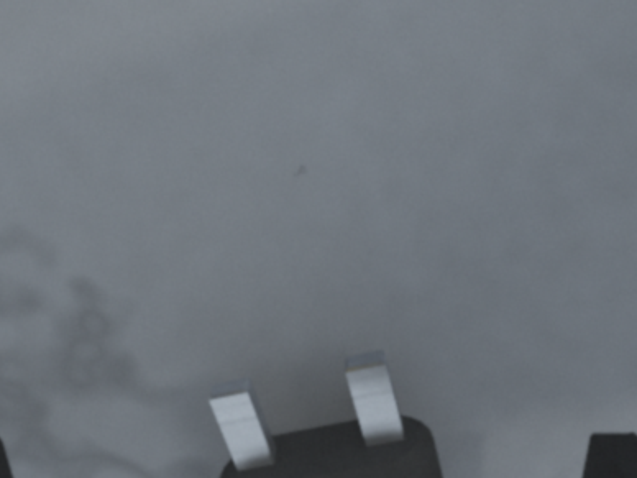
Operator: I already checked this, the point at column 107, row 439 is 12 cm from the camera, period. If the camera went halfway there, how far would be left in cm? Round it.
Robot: 6
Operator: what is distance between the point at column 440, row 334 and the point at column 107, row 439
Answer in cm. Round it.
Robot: 6
